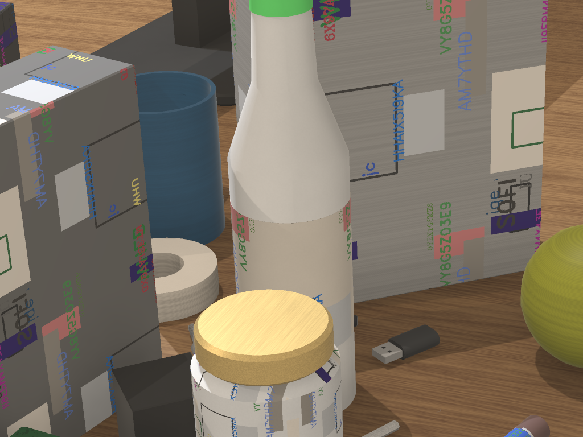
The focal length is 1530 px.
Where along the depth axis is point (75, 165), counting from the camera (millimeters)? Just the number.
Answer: 732
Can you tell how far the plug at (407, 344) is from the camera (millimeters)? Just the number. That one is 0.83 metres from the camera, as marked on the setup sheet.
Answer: 830
